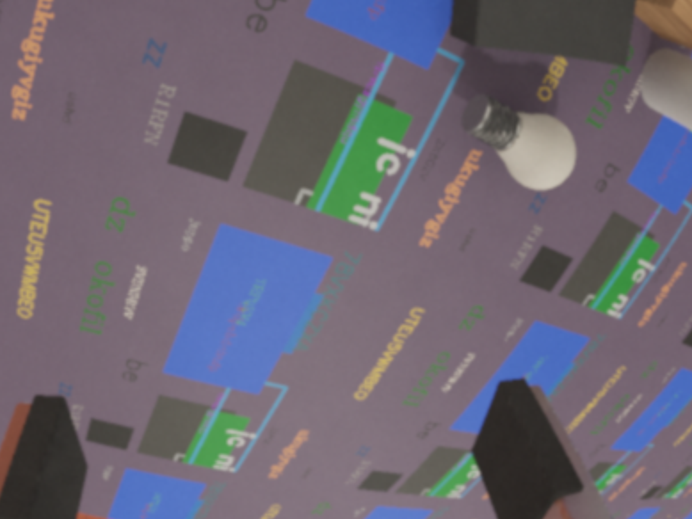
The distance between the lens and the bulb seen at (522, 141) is 193 mm.
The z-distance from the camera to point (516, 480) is 101 mm.
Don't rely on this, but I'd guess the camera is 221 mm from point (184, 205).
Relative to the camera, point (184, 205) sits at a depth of 204 mm.
